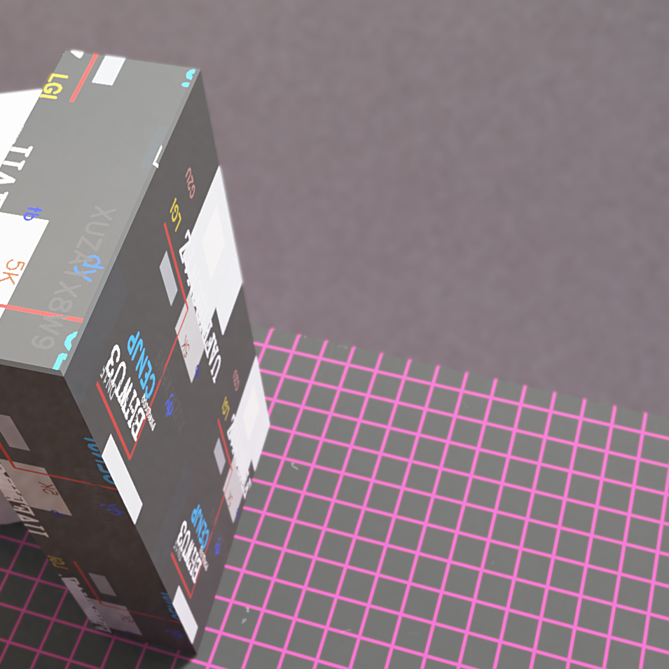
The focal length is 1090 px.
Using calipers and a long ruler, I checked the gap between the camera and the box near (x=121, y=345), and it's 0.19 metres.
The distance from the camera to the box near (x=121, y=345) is 0.19 metres.
